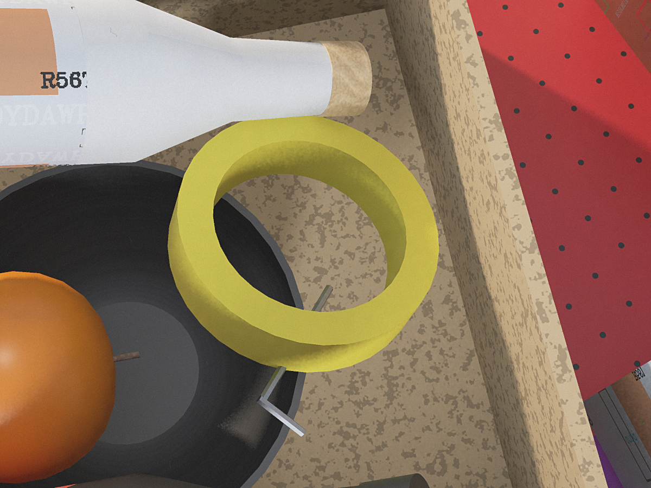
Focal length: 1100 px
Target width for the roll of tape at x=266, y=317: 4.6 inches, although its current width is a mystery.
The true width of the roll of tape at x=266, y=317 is 4 inches.
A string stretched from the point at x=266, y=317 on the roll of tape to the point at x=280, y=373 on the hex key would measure 1 inch.
